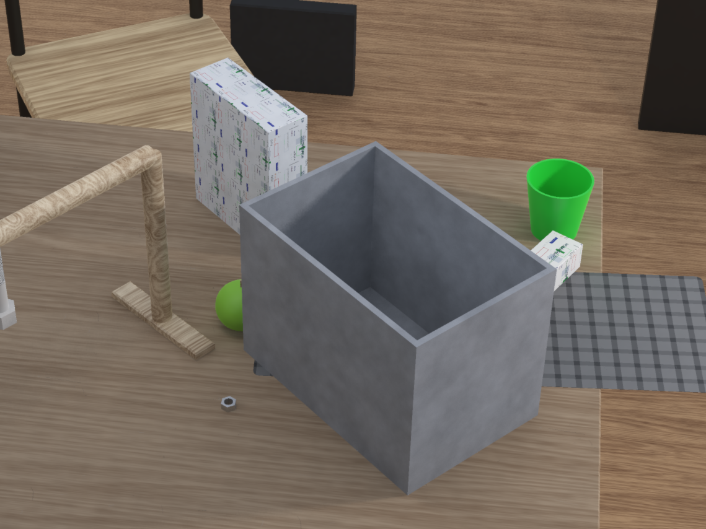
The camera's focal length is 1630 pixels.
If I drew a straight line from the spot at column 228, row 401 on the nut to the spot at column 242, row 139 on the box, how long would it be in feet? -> around 1.1 ft
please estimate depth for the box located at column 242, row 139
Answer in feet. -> around 6.6 ft
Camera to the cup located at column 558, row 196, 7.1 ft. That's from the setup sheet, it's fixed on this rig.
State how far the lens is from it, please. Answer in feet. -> 7.1 ft
